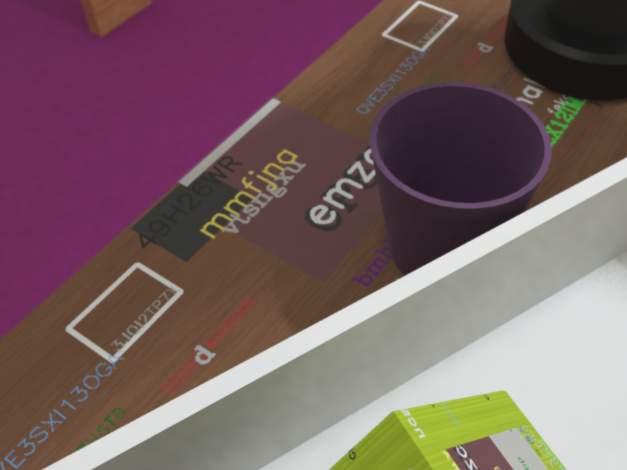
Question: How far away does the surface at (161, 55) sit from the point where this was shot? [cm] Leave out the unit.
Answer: 177.1

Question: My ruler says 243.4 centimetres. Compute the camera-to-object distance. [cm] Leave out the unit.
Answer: 243.4

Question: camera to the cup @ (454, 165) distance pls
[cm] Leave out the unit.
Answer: 53.7

